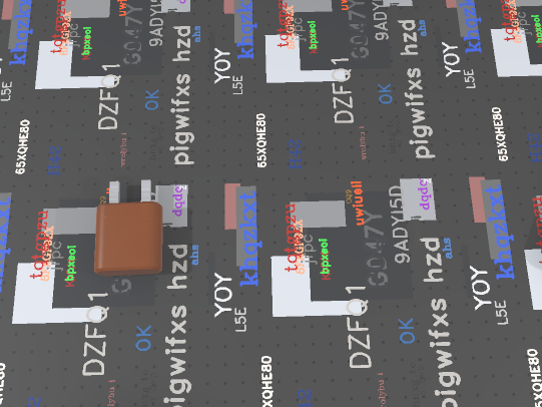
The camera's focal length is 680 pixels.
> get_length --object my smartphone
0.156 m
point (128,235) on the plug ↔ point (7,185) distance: 0.104 m
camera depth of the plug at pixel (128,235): 0.45 m
